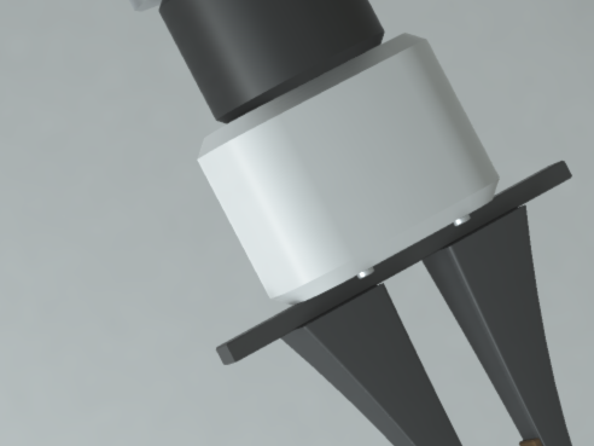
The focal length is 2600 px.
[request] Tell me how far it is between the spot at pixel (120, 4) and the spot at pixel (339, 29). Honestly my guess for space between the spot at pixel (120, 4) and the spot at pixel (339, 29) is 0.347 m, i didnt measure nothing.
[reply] 0.253 m
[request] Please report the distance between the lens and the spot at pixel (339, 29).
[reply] 0.741 m
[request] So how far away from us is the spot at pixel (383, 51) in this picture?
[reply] 0.752 m
